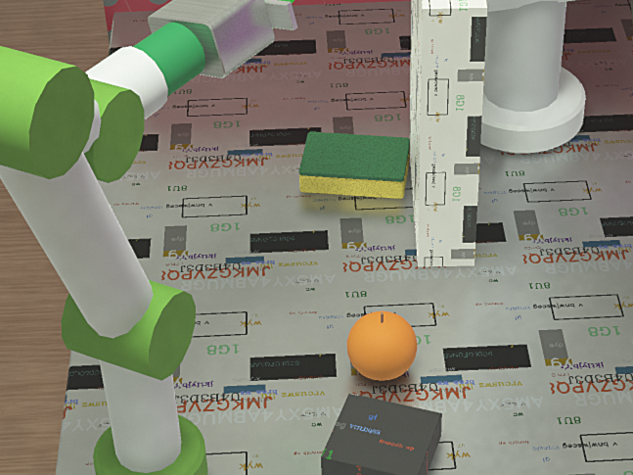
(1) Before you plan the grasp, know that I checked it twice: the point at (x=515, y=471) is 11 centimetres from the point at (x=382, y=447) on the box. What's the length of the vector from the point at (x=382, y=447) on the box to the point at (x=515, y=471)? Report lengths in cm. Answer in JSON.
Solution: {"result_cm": 11}
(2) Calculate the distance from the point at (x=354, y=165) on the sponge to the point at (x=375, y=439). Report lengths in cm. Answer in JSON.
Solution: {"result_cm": 36}
